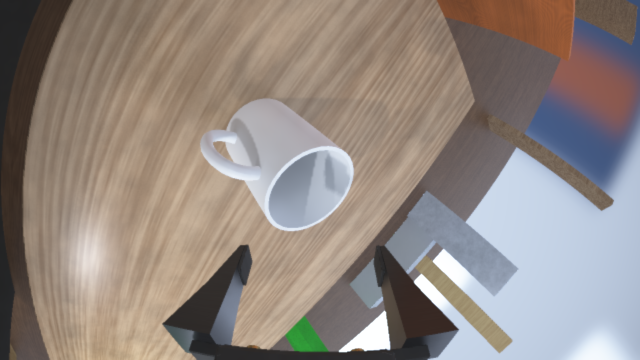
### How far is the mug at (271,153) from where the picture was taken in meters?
around 0.179 m

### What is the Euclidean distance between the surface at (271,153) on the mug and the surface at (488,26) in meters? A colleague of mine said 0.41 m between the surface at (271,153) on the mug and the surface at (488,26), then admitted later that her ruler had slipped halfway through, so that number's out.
around 0.668 m

